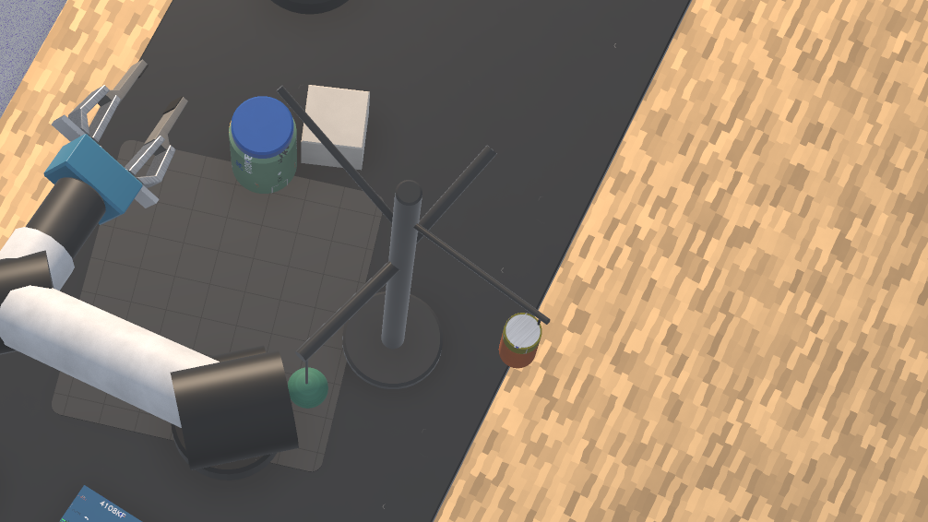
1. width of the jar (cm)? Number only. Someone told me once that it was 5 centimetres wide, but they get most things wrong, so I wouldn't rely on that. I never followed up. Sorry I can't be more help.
7
